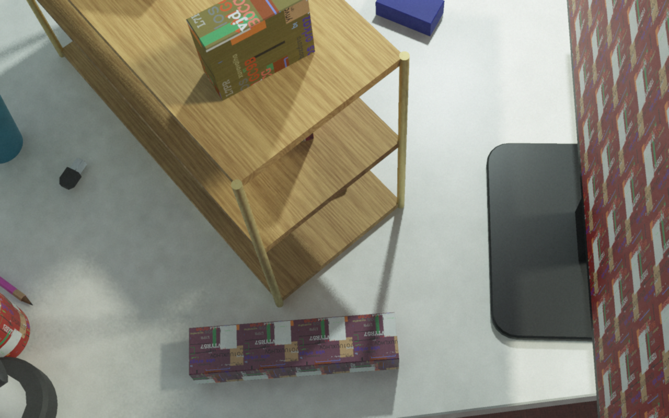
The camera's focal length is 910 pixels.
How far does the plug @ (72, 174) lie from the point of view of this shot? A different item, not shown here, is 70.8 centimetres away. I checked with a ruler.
roughly 100.5 centimetres
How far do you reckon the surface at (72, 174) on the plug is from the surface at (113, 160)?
roughly 4.7 centimetres
